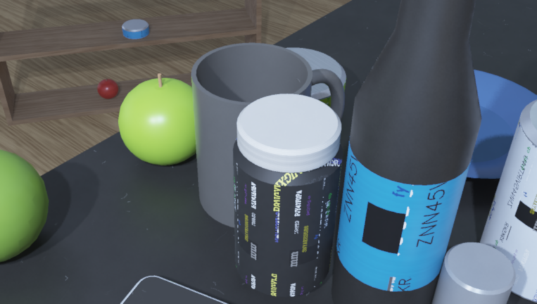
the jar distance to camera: 324 millimetres
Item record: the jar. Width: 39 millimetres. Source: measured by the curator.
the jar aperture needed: 39 millimetres
